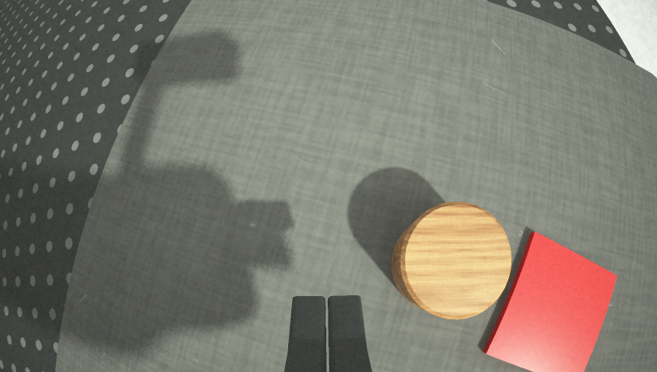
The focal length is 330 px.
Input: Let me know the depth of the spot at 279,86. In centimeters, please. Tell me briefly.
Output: 16.7 centimeters or so.
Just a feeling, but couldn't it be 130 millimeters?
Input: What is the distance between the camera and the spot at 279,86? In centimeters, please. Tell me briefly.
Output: About 16.7 centimeters from the camera.
